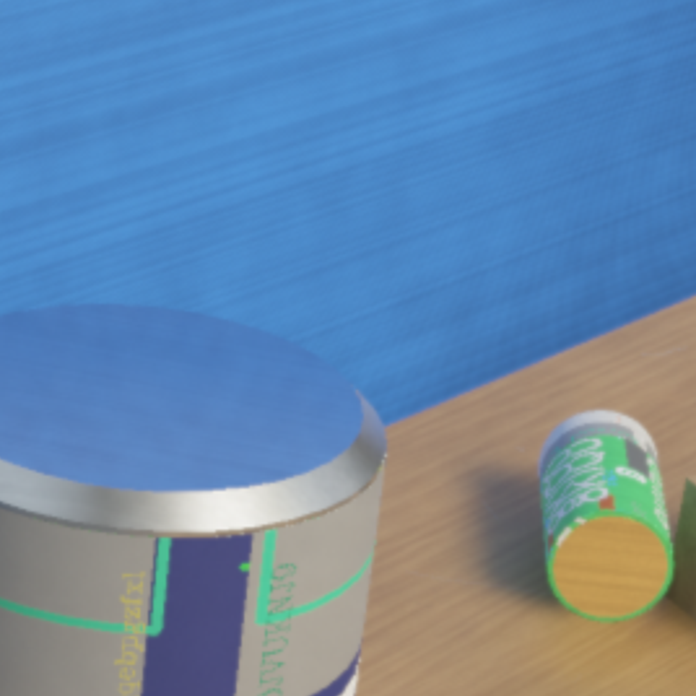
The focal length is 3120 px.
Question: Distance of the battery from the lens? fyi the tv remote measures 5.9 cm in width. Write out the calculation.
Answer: Real span ≈ 2.5 cm
Edge pixels: (543, 521), (664, 511)
Apparent span = √((664 - 543)² + (521 - 511)²) = 121 px
Depth = focal length · real span / apparent span = 3120 · 2.5 / 121 = 64.5 cm
